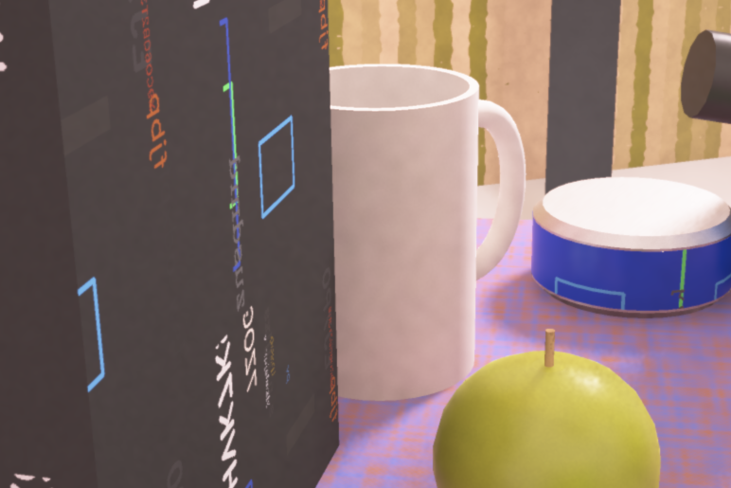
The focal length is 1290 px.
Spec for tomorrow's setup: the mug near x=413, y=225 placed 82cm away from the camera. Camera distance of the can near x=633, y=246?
49.9cm
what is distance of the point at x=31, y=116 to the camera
22cm
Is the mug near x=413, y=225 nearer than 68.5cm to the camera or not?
yes
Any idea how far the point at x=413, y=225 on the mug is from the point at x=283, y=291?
9.1cm
